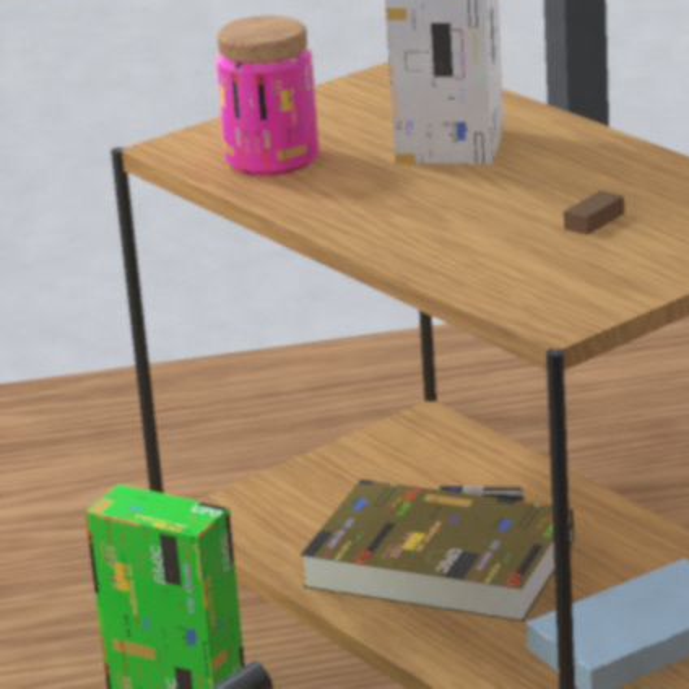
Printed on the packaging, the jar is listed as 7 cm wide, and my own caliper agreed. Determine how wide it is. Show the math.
Actual span = 7.0 cm (as stated)
Answer: 7.0 cm
